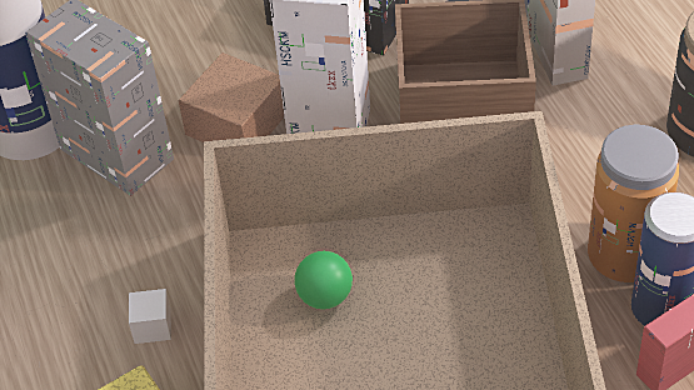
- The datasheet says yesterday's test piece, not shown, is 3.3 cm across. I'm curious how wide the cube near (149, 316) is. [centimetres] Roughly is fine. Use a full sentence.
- Edge to edge, the cube near (149, 316) spans 4 cm.
